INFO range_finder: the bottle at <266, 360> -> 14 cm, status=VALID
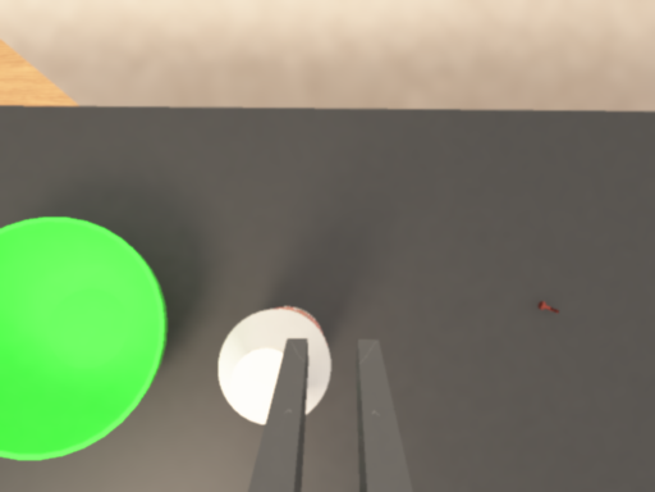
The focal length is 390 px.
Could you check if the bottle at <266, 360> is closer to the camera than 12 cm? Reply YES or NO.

NO

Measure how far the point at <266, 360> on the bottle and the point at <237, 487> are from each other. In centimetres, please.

~16.1 cm

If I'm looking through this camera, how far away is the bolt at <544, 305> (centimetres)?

~26.9 cm

